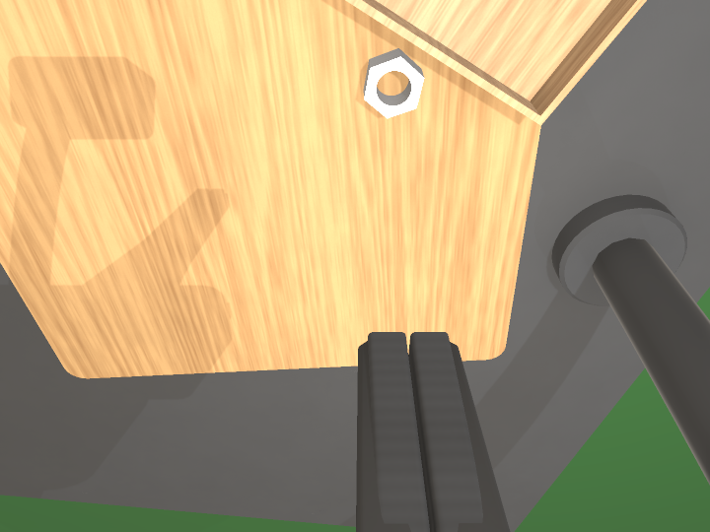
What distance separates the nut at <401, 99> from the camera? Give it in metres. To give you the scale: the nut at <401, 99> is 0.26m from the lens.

The distance from the camera to the nut at <401, 99> is 0.26m.

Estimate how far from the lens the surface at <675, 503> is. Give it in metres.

The camera sees the surface at <675, 503> at a depth of 1.726m.

